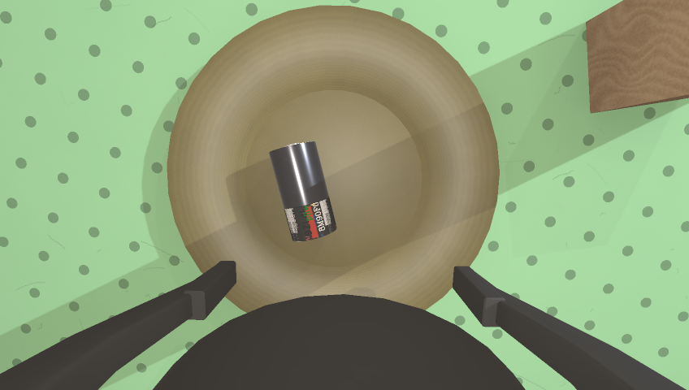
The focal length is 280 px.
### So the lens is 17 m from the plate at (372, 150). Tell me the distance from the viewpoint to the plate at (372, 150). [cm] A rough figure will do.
Roughly 17 cm. The 17 m figure must have the wrong number or unit.

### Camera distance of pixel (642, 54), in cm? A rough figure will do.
about 14 cm

